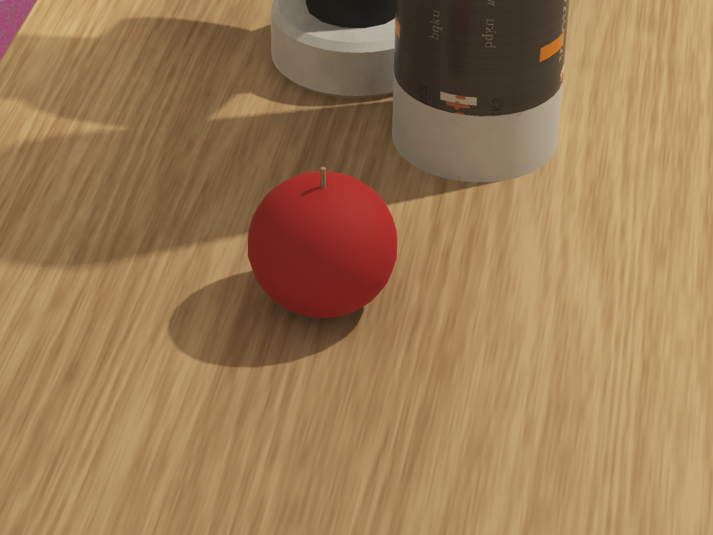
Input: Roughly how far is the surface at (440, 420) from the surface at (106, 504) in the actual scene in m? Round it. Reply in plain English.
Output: ~0.15m
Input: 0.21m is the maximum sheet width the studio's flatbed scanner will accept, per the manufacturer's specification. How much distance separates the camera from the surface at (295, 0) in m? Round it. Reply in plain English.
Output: Somewhere near 1.19m.
